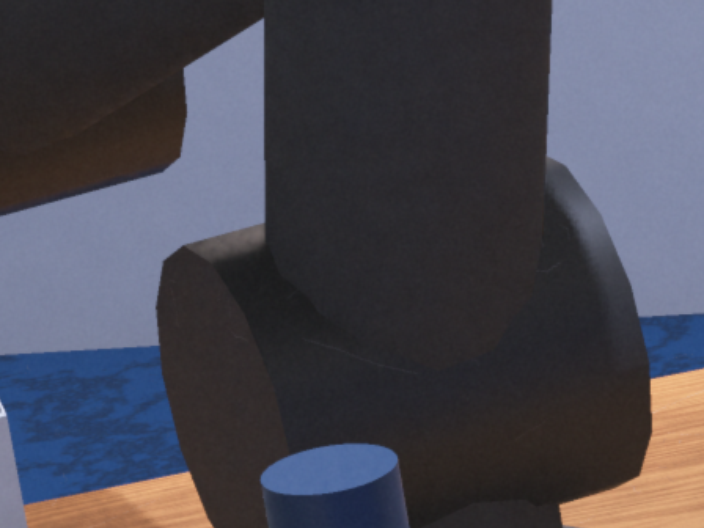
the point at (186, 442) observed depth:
169 centimetres
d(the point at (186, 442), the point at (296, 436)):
9 centimetres
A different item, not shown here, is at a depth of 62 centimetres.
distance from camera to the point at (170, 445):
435 centimetres
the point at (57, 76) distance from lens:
170 centimetres
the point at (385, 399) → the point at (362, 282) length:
4 centimetres
